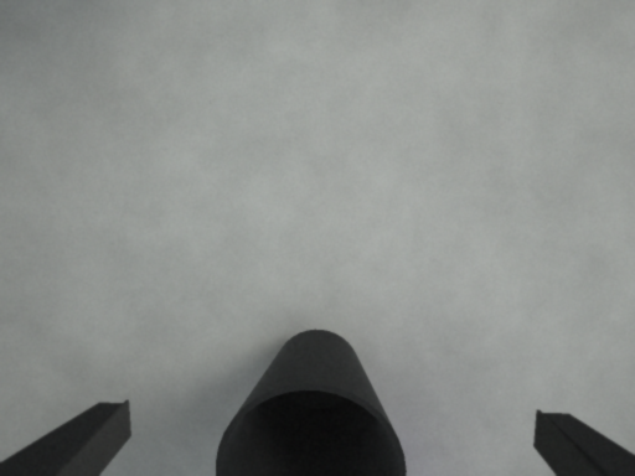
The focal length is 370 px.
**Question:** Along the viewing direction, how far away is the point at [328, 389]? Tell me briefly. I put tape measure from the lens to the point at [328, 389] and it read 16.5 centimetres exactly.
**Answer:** I'll go with the given 16.5 centimetres.

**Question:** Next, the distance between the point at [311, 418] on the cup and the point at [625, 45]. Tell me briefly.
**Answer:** 31.9 centimetres

